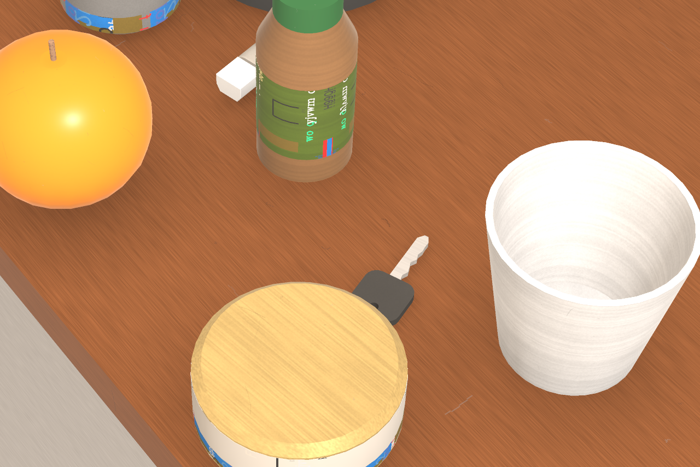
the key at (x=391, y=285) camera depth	29.2 in
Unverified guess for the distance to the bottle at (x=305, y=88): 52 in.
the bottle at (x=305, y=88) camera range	29 in
